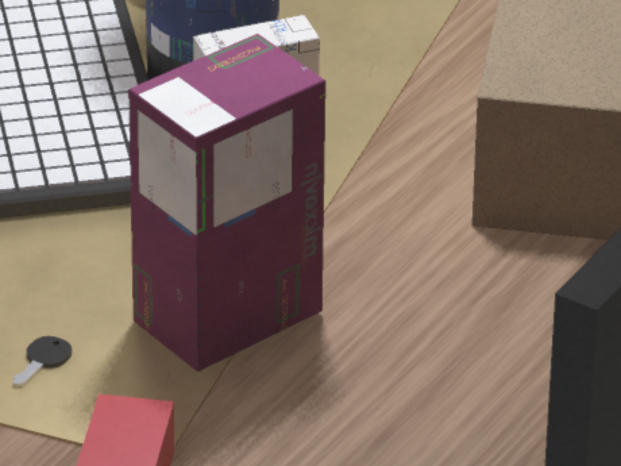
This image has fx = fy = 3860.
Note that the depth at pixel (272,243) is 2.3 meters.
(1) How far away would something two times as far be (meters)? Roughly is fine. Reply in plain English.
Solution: That comes to 4.6 meters.
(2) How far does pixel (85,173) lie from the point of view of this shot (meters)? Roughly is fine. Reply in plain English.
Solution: Depth: 2.4 meters.
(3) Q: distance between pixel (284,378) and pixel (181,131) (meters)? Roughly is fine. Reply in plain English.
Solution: I get 0.2 meters.
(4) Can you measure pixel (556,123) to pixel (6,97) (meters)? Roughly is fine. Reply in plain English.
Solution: It comes to 0.4 meters.
